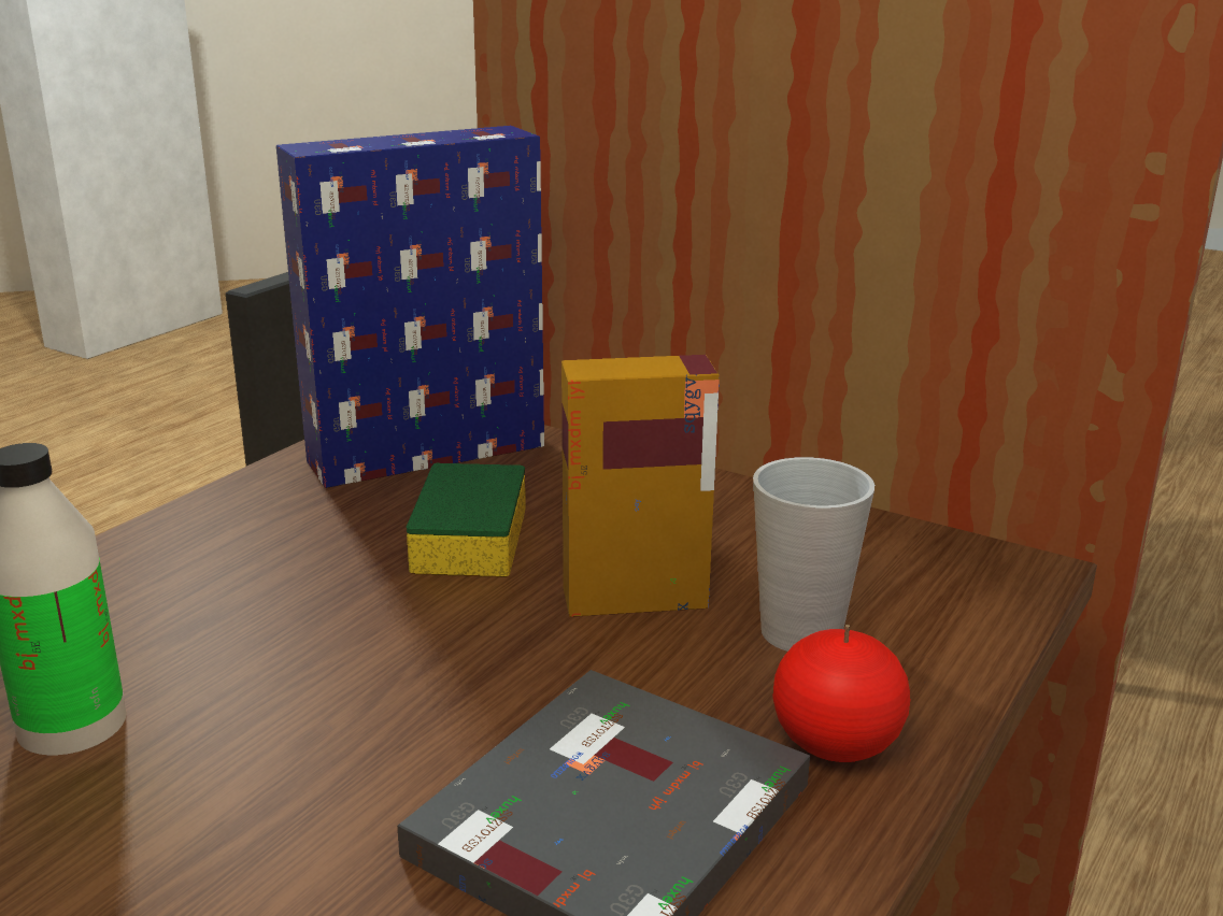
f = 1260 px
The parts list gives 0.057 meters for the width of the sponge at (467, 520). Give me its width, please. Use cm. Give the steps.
Physical span = 5.7 cm, as given
No estimate is needed, so the answer is 5.7 cm.
